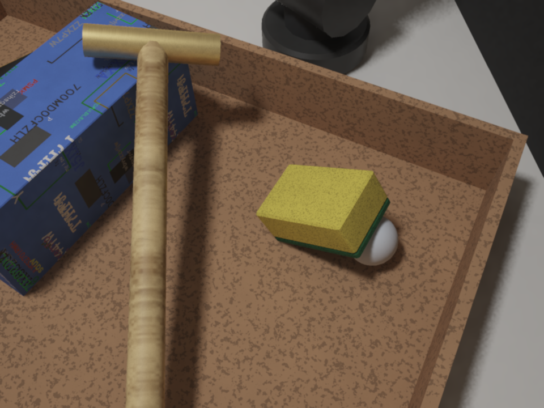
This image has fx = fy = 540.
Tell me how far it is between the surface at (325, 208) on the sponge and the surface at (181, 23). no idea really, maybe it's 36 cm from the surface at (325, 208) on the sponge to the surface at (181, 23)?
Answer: The distance is about 25 cm.
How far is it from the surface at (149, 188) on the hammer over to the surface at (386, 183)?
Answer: 22.6 cm or so.
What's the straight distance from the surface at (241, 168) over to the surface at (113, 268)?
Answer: Close to 15 cm.
